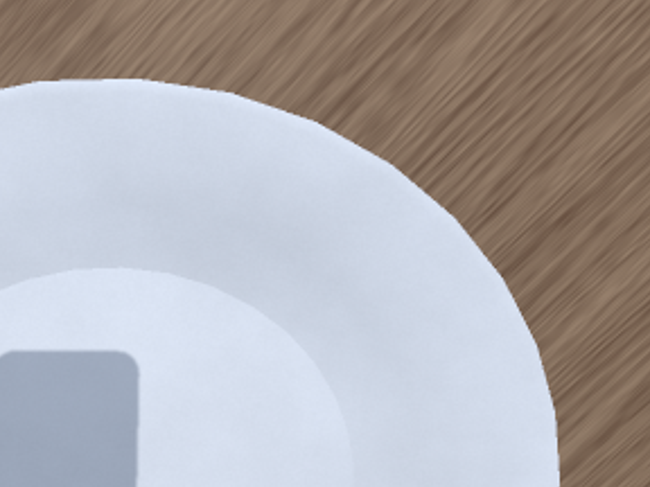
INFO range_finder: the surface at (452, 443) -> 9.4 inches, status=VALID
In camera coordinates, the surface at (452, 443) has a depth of 9.4 inches.
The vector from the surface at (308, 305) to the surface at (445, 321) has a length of 1.1 inches.
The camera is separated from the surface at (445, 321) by 8.9 inches.
